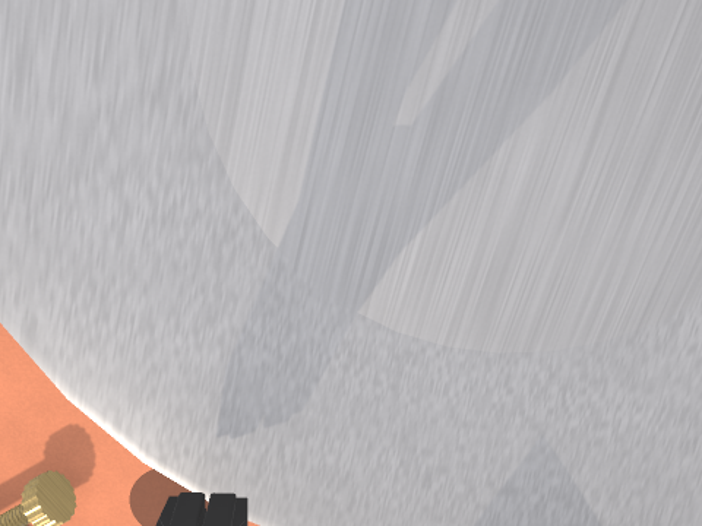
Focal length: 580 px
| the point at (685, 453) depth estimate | 0.153 m |
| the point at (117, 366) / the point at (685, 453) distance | 0.142 m |
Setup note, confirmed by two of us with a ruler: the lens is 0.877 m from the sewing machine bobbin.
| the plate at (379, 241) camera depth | 0.139 m |
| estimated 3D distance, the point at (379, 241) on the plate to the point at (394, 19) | 0.049 m |
